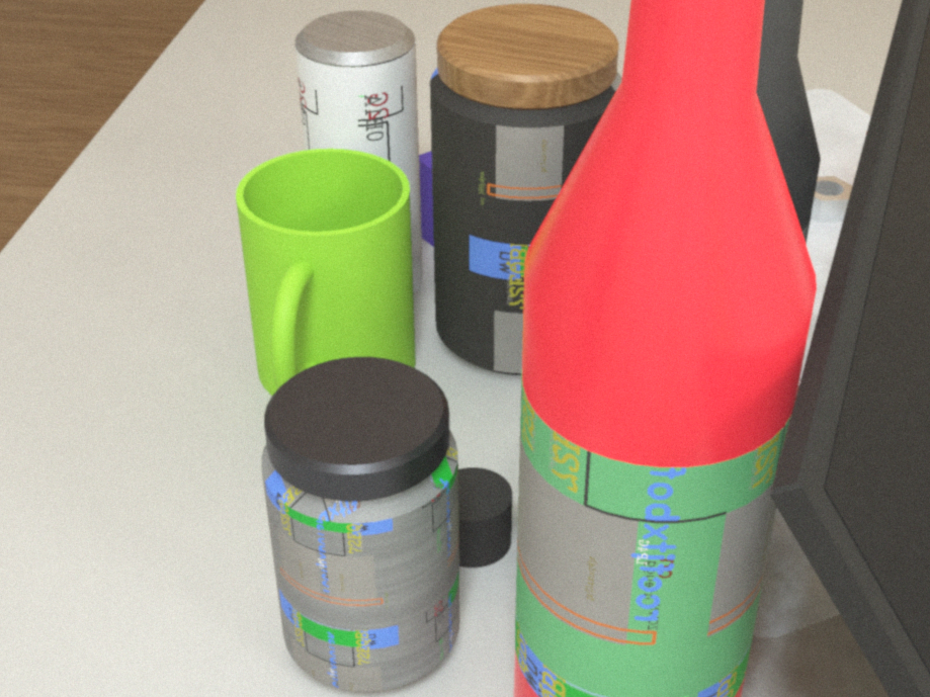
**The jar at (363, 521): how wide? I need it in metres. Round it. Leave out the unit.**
0.06

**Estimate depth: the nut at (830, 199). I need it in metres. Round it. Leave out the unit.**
0.73

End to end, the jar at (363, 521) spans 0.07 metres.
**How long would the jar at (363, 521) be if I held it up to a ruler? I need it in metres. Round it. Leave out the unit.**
0.07

